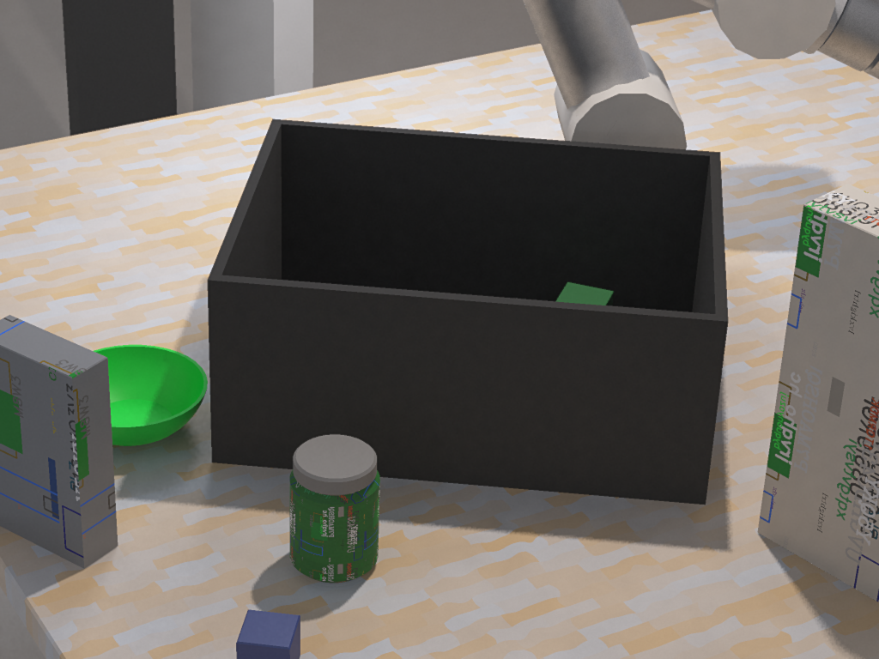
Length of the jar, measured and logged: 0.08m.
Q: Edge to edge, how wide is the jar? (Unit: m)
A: 0.05m wide.
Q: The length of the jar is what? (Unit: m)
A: No need to estimate: it's 0.08m.
